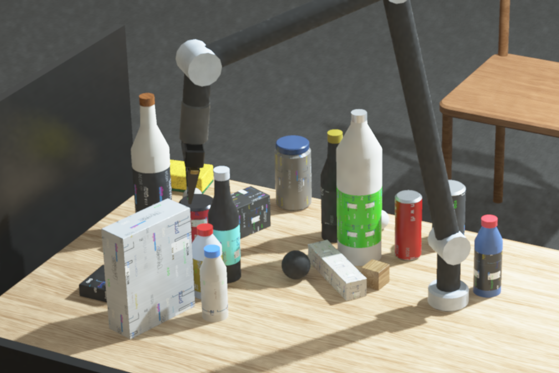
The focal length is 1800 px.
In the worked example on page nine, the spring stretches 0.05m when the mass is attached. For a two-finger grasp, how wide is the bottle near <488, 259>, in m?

0.05m

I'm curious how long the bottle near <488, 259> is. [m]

0.16m

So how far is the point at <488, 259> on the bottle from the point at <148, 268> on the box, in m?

0.64m

